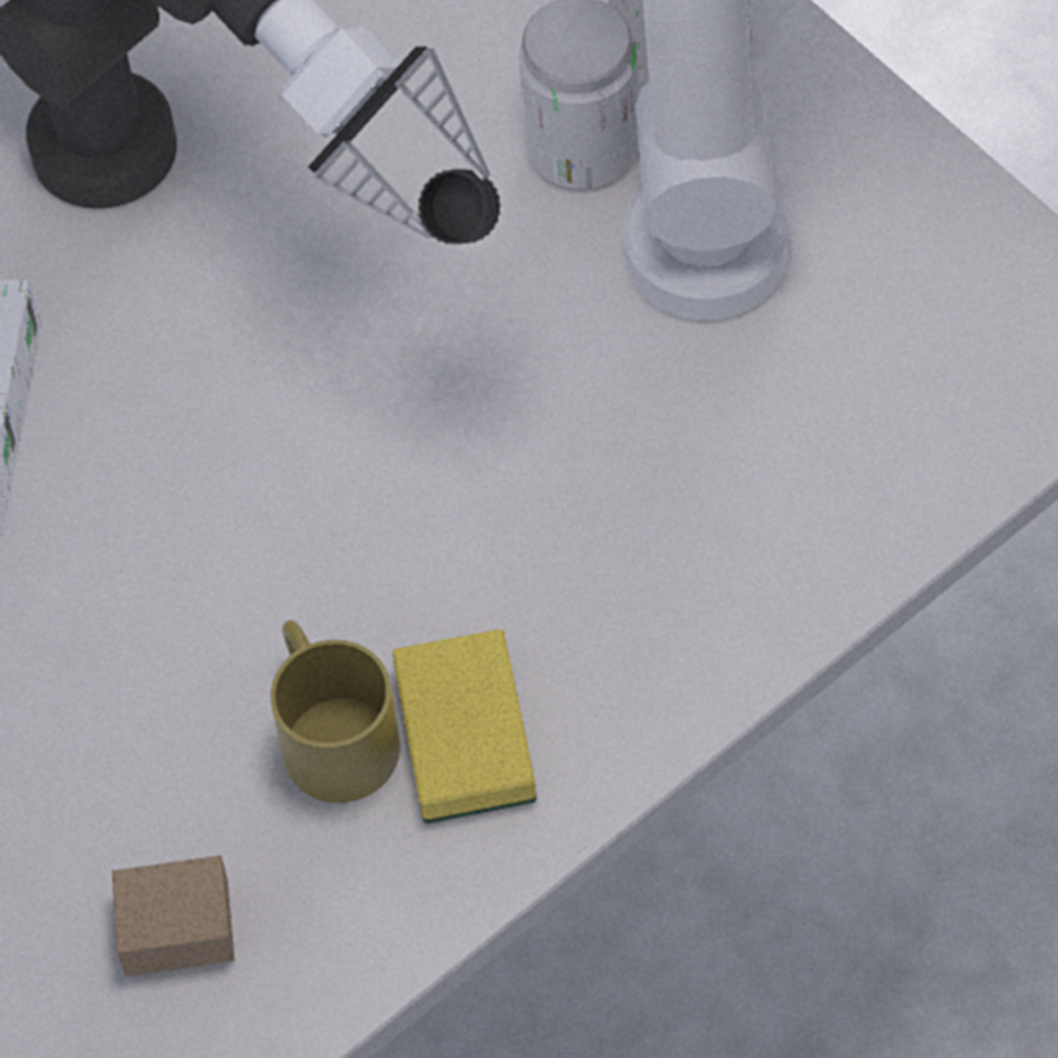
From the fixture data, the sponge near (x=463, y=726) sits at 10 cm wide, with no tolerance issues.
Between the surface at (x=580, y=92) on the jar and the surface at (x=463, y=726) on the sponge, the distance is 62 cm.
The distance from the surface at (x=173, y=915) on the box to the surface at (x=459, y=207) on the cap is 65 cm.
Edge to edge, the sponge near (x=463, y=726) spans 10 cm.
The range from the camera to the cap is 320 cm.
